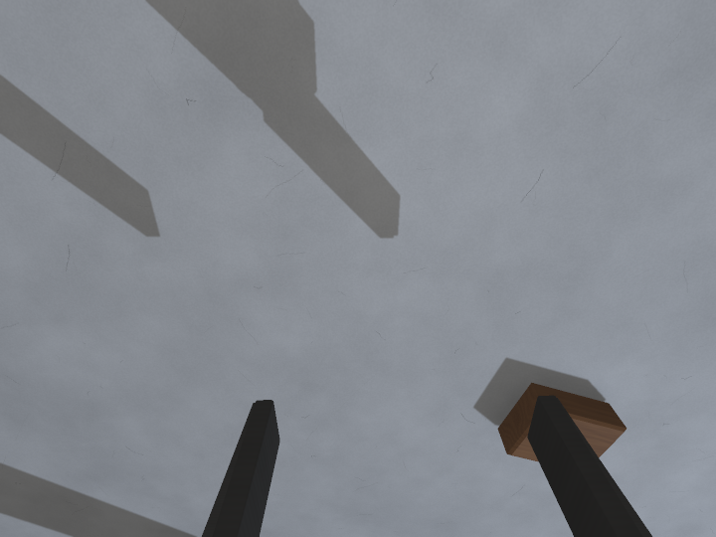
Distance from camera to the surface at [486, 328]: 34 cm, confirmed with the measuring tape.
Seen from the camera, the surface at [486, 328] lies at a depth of 34 cm.
